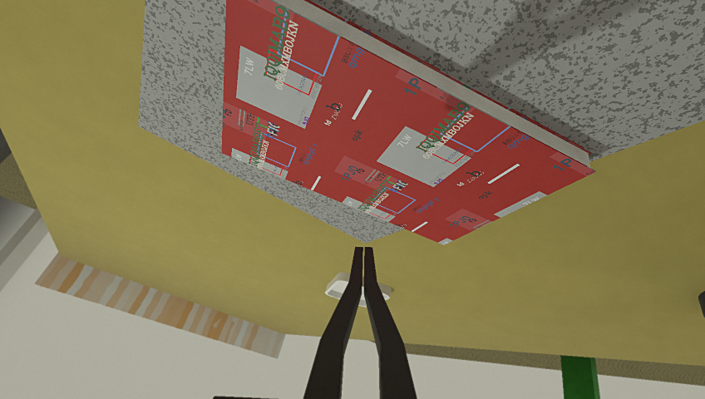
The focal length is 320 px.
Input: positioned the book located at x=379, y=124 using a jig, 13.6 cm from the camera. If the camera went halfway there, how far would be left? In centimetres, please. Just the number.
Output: 6.8
